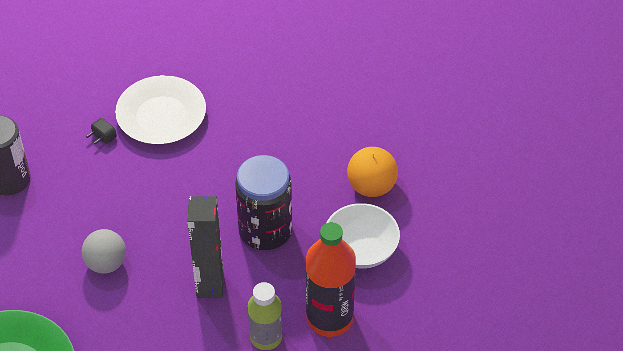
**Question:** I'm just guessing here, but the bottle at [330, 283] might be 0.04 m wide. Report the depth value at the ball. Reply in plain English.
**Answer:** Estimated at 2 m.

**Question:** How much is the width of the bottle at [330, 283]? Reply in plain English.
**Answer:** 0.07 m wide.

